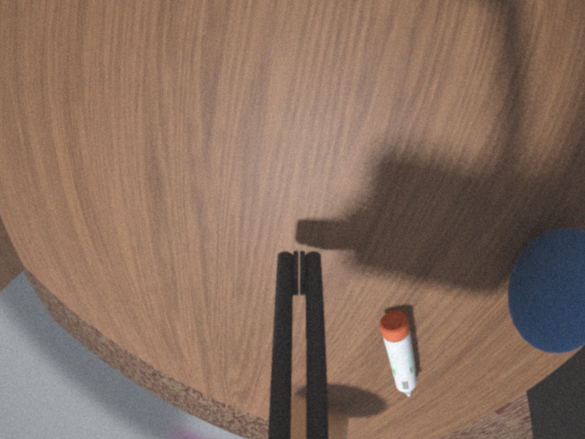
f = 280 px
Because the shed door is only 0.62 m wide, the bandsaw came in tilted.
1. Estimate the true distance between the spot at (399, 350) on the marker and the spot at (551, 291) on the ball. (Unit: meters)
0.095 m
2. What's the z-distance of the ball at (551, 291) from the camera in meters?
0.067 m
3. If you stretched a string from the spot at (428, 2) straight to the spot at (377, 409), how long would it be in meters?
0.319 m
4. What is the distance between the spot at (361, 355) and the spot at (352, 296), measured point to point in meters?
0.064 m
